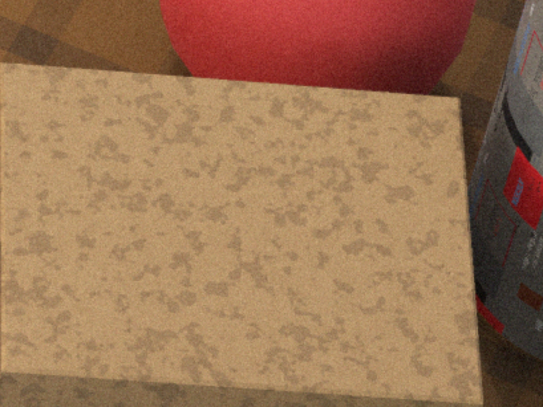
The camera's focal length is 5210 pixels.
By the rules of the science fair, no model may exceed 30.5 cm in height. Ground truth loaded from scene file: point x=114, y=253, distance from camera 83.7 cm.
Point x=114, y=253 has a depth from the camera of 83.7 cm.
